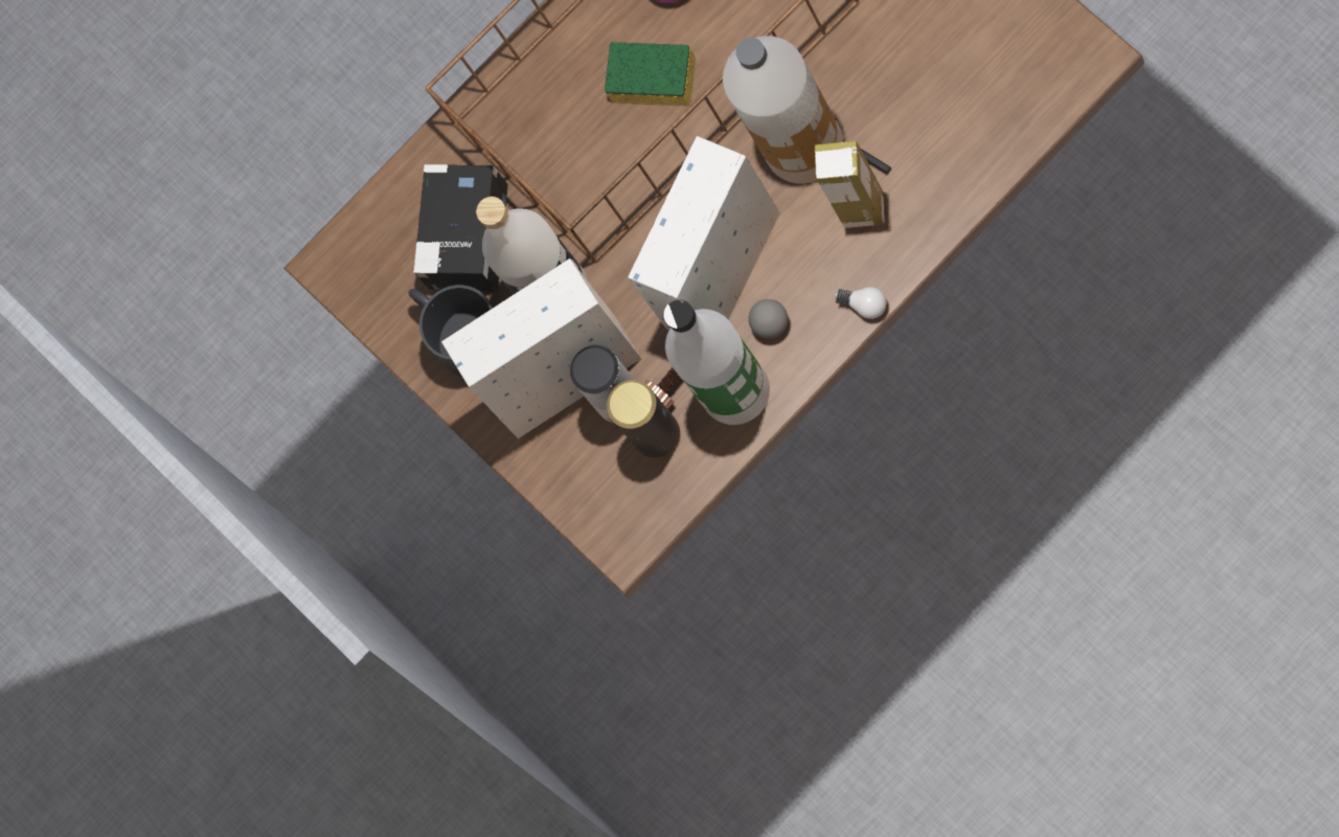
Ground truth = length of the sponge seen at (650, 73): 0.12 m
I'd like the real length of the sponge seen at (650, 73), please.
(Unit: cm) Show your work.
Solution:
True span ~ 12.0 cm (given)
There's nothing to calculate: the length is 12.0 cm.
